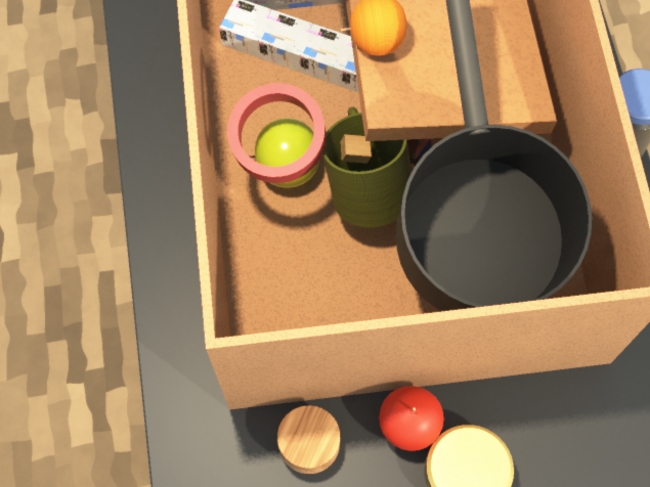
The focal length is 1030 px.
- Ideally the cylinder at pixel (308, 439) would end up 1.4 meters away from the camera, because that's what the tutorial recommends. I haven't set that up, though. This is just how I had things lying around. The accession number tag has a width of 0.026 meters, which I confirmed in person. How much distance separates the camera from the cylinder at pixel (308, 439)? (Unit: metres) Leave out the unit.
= 1.014
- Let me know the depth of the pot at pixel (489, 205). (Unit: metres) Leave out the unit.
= 1.013
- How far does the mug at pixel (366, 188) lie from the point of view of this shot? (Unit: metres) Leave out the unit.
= 1.025
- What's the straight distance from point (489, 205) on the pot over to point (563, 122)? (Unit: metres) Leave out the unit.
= 0.172
